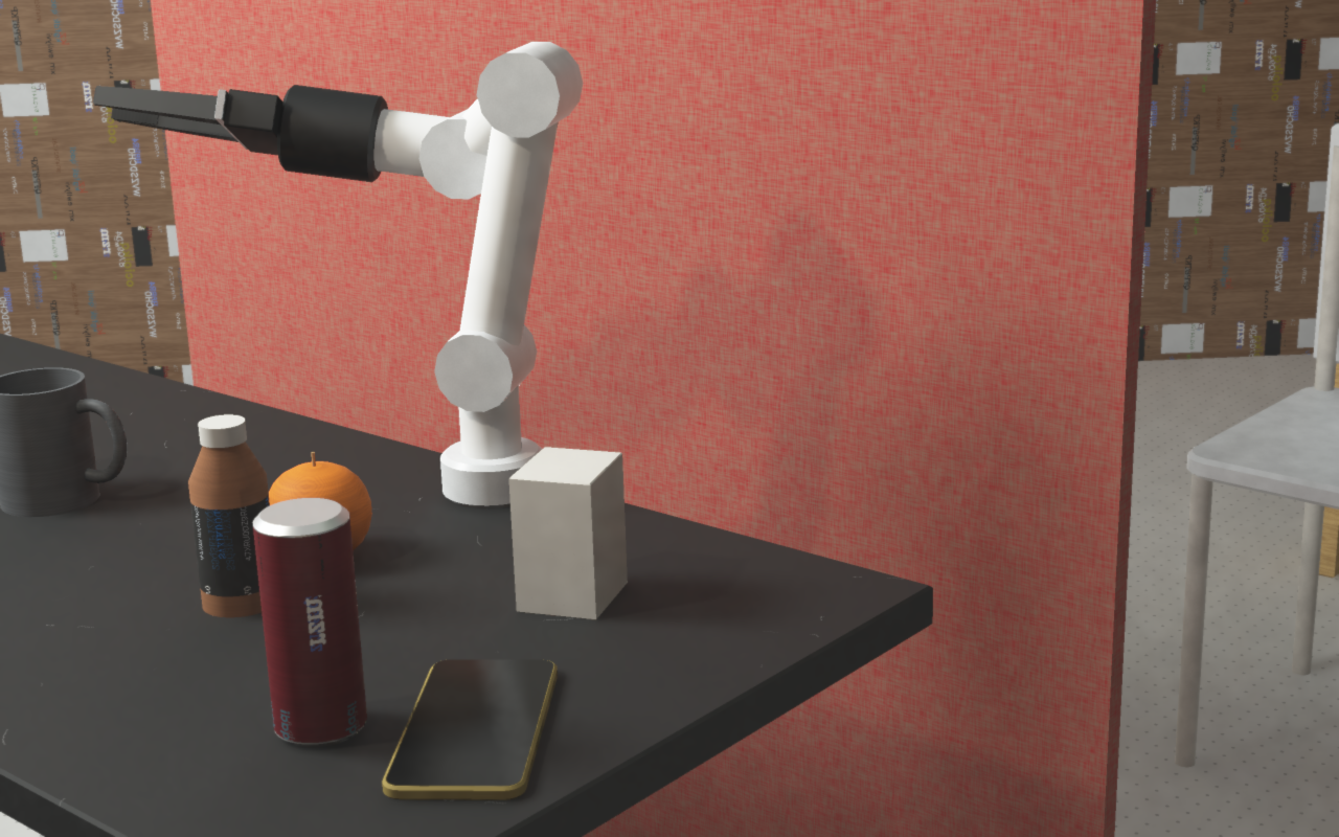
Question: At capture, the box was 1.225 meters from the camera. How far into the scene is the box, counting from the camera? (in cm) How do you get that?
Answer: Distance = 122.5 cm (as stated)
So the depth is 122.5 cm.
